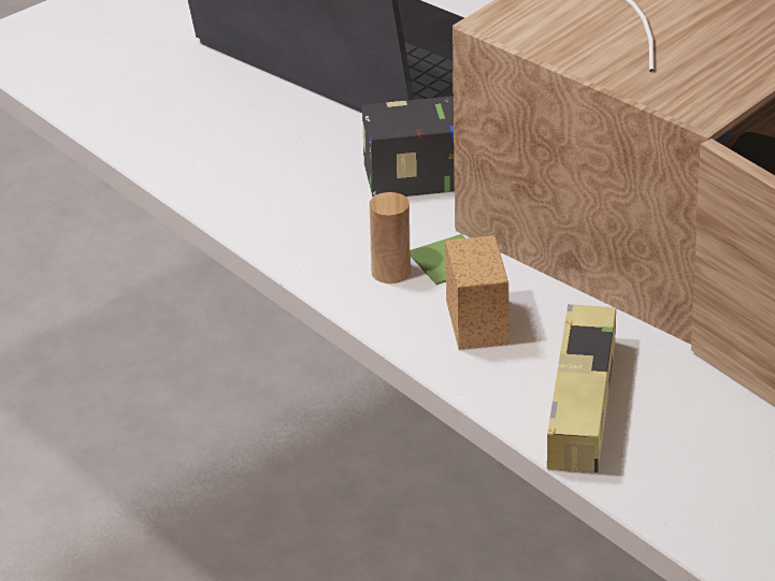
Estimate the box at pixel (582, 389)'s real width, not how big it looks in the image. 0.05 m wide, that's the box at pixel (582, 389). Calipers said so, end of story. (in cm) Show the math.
Actual size = 5.0 cm, as given
No estimate is needed, so the answer is 5.0 cm.
